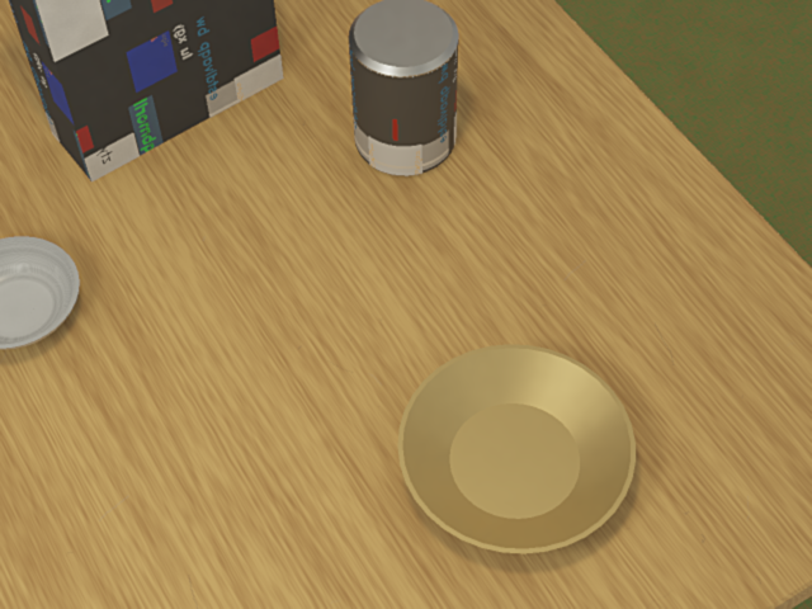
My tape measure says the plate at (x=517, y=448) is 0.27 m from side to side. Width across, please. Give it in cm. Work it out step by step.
Actual size ≈ 27.0 cm (from the question)
Answer: 27.0 cm
